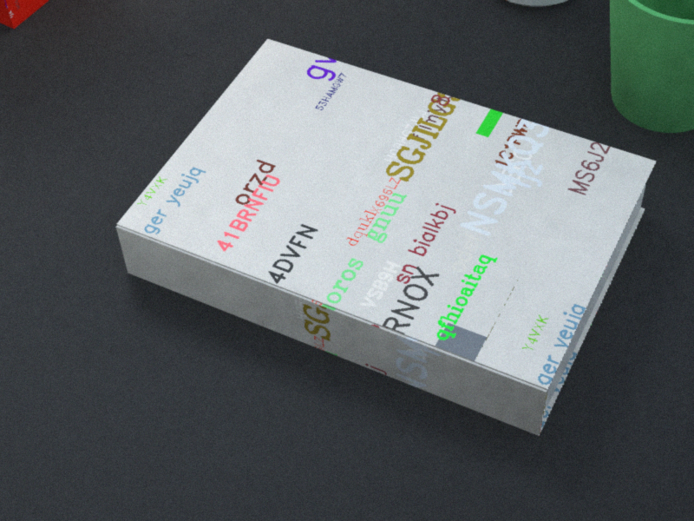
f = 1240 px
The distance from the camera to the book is 566mm.
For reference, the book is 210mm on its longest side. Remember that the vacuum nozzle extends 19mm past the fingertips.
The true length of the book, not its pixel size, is 210mm.
